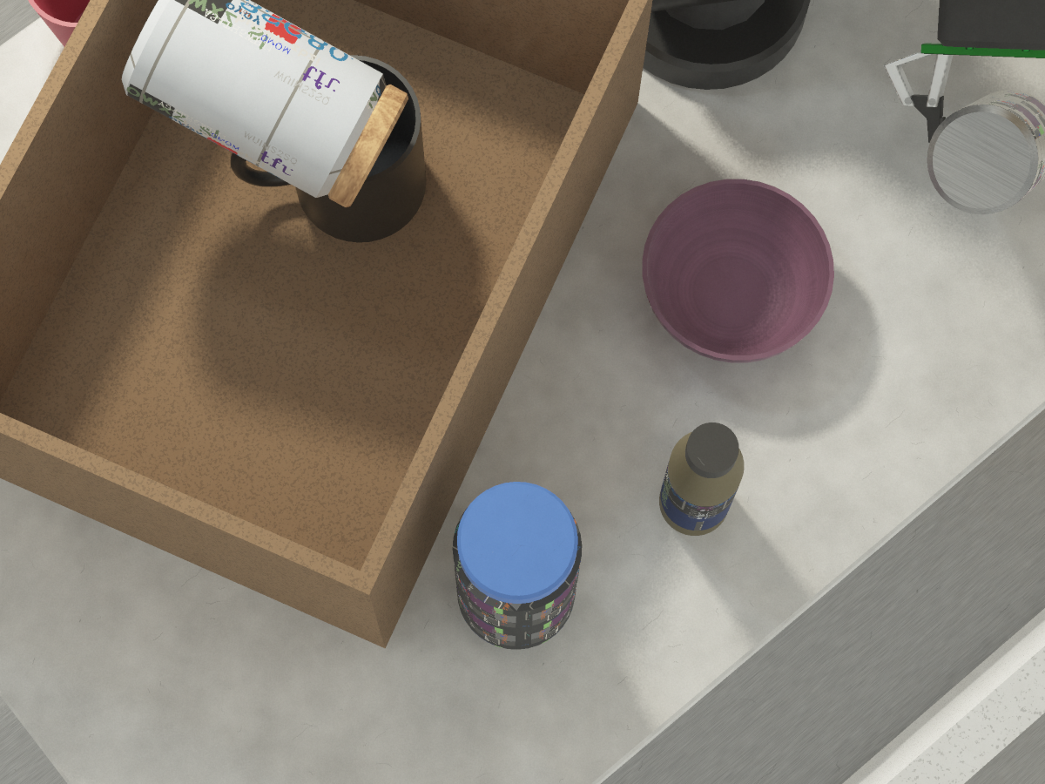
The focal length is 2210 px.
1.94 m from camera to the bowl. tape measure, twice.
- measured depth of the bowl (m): 1.94
